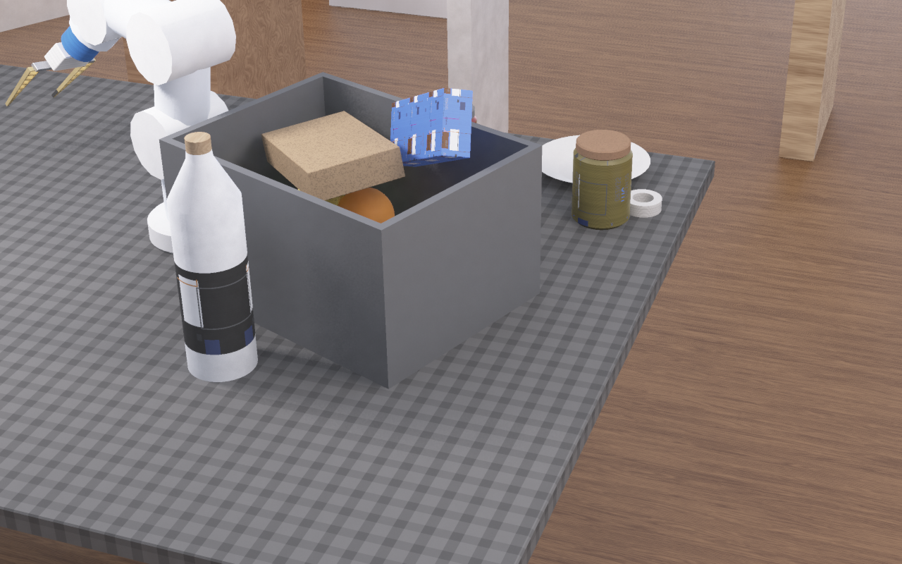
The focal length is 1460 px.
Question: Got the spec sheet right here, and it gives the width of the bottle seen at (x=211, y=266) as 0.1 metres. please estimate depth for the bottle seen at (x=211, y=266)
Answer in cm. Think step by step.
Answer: Actual span = 10.0 cm (as stated)
Endpoints: (174, 261), (246, 252)
Span in pixels = √((246 − 174)² + (261 − 252)²) = 73 px
Depth = focal length × actual span / span in pixels = 1460 × 10.0 / 73 = 200.0 cm
